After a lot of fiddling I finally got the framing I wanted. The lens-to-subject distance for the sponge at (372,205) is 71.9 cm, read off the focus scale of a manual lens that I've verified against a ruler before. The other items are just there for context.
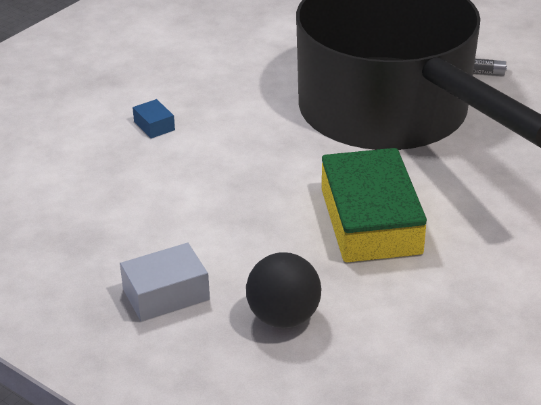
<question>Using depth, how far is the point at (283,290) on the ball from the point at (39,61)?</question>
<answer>about 38 cm</answer>
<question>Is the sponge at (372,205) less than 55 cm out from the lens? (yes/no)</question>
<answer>no</answer>
